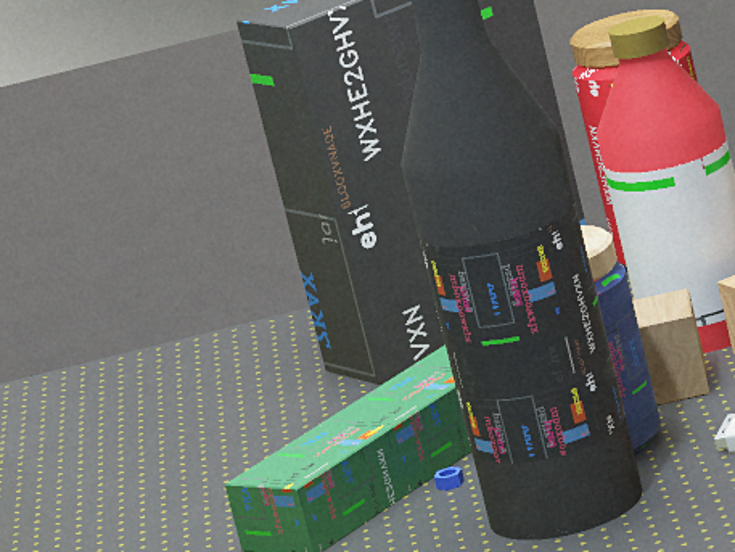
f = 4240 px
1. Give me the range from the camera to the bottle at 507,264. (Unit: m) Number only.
2
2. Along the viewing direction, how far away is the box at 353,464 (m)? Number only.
2.1
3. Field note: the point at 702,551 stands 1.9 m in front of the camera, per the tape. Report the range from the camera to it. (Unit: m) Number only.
1.9
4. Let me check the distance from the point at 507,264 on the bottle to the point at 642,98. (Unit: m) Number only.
0.2
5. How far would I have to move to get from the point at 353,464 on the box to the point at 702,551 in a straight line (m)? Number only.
0.2
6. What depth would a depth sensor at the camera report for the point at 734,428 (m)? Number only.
2
